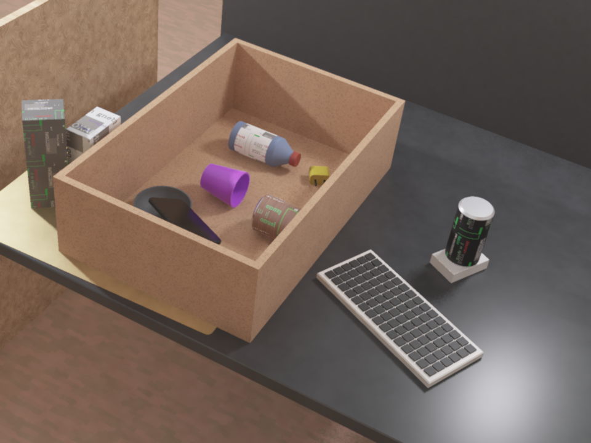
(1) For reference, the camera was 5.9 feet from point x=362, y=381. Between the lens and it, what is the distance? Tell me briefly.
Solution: Using the given value, 5.9 feet.
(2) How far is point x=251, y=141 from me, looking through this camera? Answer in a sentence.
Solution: It's 7.4 feet away.
